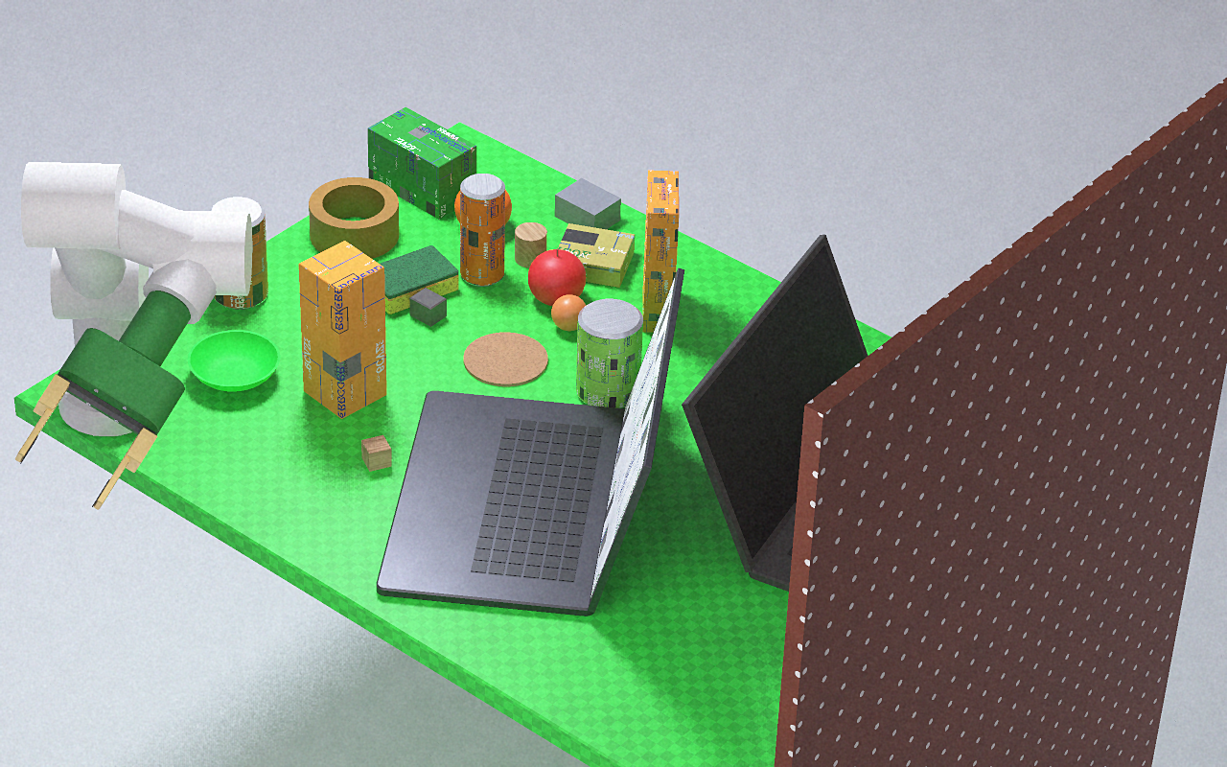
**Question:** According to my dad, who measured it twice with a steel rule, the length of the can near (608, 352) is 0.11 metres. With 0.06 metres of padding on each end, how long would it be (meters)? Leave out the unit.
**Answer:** 0.23

